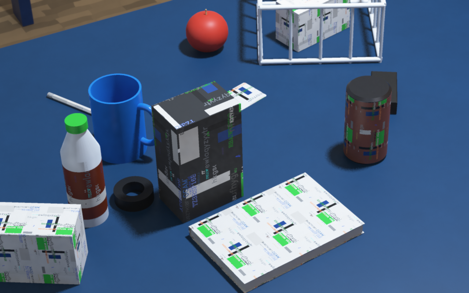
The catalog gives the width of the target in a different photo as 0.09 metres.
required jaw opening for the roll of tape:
0.06 metres.
